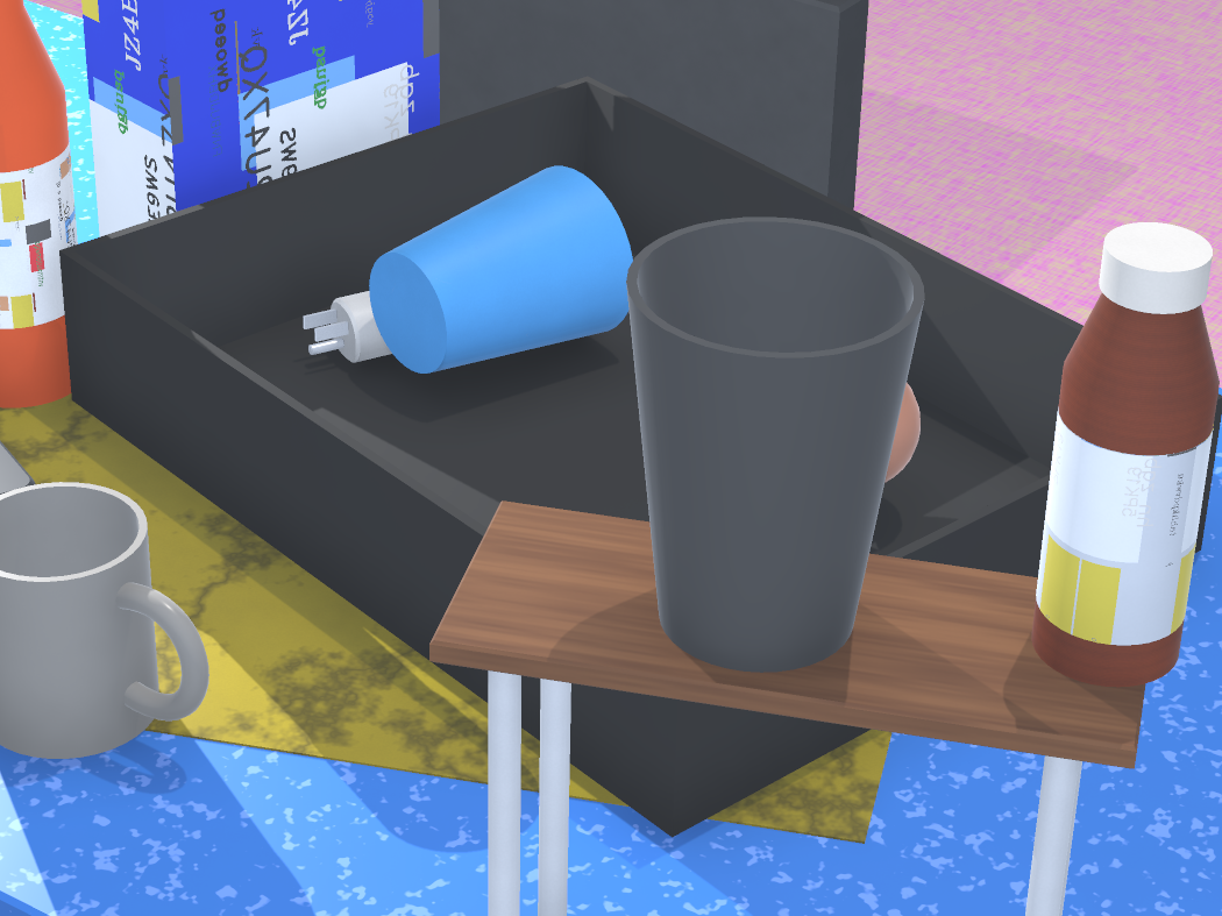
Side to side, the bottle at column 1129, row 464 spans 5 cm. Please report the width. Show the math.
Real size ≈ 5.0 cm (your figure)
So the width is 5.0 cm.
